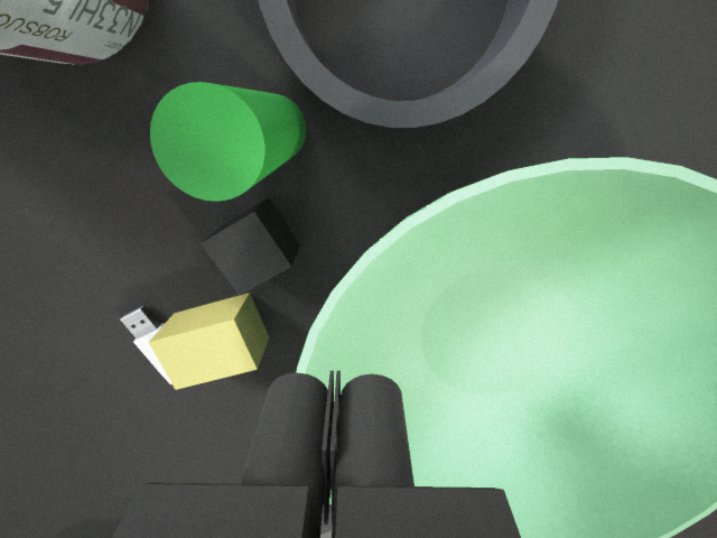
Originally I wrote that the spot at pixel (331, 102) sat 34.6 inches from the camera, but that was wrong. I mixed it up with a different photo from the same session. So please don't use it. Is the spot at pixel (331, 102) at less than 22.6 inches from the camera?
Yes.
